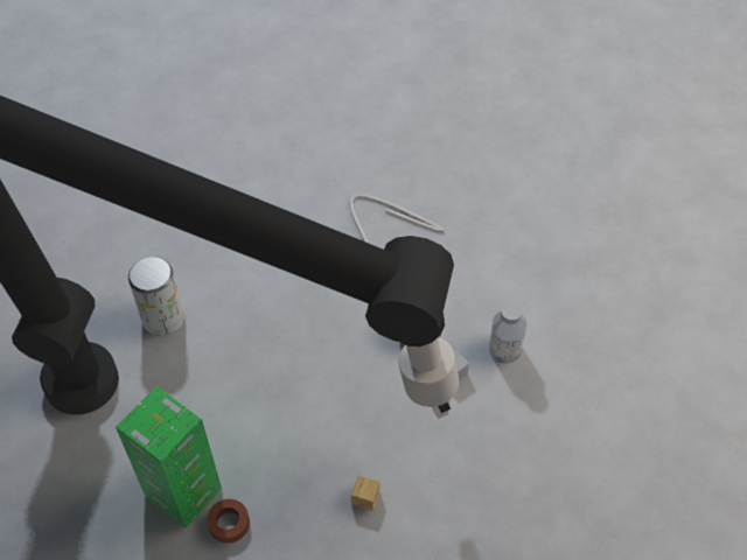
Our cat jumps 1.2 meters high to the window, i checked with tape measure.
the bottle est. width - 0.05 meters.
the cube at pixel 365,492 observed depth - 1.53 meters.
